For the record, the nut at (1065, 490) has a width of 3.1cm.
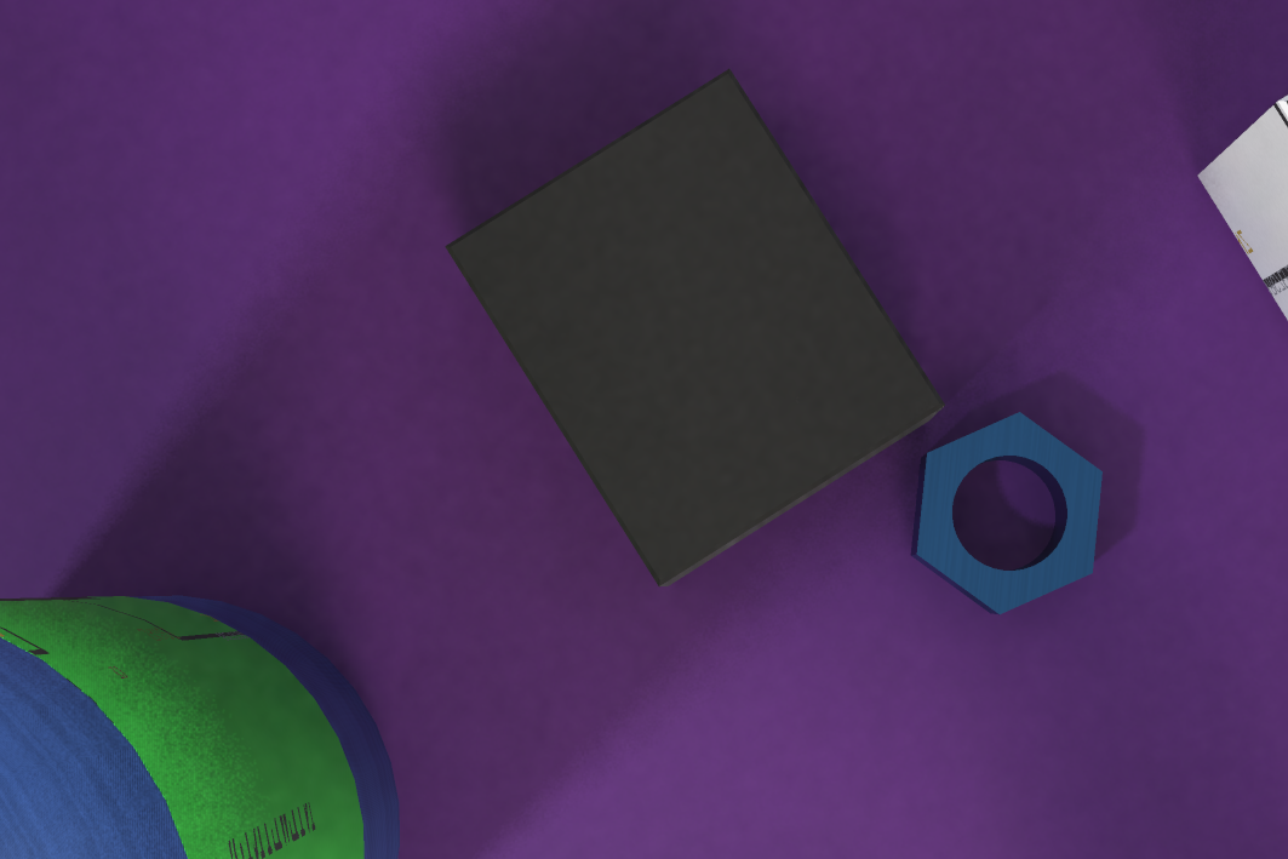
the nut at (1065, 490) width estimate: 3.1cm
